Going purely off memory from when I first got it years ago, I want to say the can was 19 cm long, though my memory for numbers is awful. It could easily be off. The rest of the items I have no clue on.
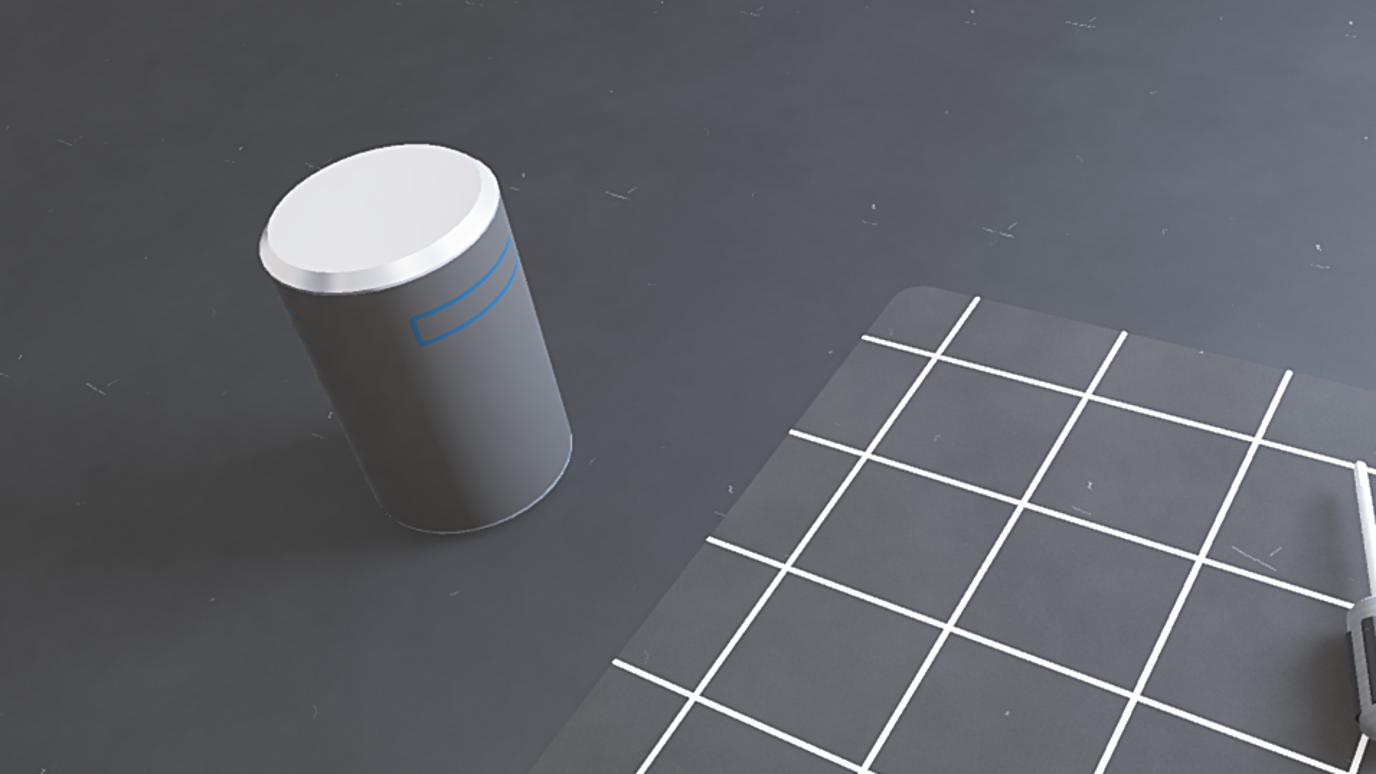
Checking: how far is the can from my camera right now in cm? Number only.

36.7

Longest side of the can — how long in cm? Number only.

12.5

